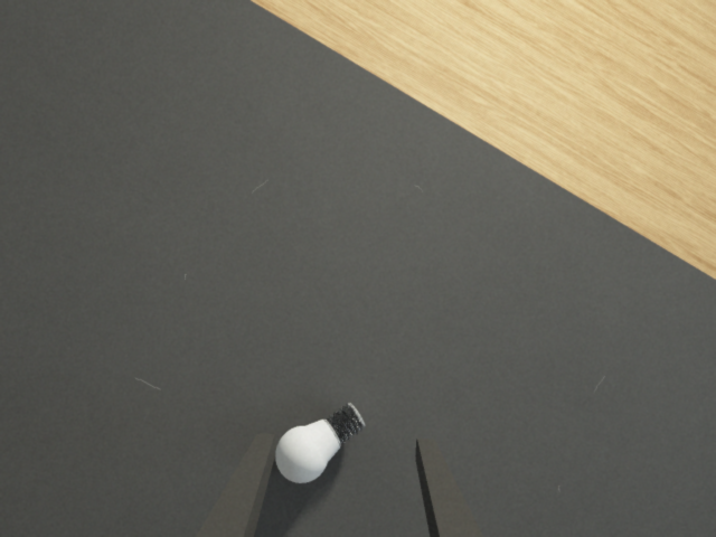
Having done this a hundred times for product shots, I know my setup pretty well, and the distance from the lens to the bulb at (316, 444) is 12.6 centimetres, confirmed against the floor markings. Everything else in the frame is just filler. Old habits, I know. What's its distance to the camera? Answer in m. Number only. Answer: 0.126
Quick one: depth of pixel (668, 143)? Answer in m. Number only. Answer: 1.116
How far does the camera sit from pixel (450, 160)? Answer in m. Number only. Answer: 0.178
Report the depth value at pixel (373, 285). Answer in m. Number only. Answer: 0.157
